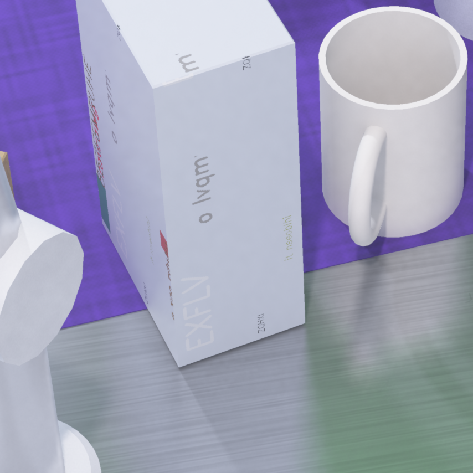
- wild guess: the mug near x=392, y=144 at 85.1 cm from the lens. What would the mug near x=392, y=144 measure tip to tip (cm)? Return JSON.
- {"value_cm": 10.6}
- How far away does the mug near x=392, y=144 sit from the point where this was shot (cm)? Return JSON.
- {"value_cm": 116.1}
